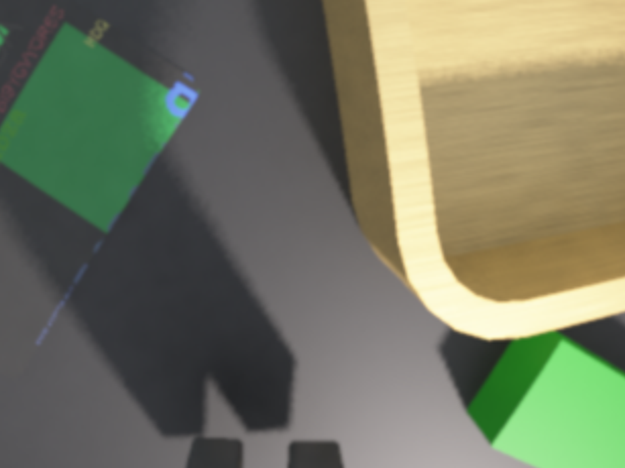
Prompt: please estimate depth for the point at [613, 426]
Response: Looks like 15.2 centimetres.

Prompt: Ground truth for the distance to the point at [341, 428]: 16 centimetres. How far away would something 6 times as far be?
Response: That would be 96 centimetres.

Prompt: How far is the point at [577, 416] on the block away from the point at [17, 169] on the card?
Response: 14.4 centimetres

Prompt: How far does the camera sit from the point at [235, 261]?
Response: It's 14.8 centimetres away.

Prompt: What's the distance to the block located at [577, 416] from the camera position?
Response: 14.8 centimetres.

